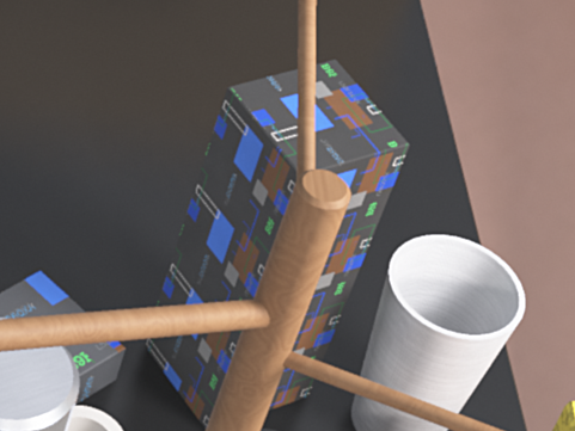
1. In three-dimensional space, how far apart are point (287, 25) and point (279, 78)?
366 mm
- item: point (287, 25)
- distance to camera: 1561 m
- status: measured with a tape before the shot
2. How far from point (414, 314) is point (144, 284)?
197 mm
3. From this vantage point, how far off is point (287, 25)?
It looks closer to 1561 mm, so I'd double-check that 1561 m.
